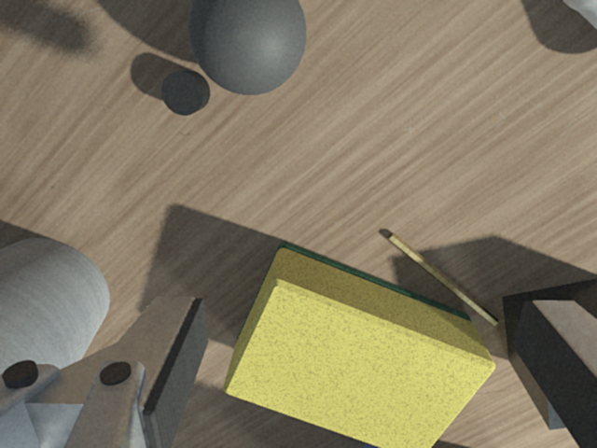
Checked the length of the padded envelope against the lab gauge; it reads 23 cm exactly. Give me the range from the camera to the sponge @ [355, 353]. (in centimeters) 16.8
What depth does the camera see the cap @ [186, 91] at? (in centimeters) 15.5
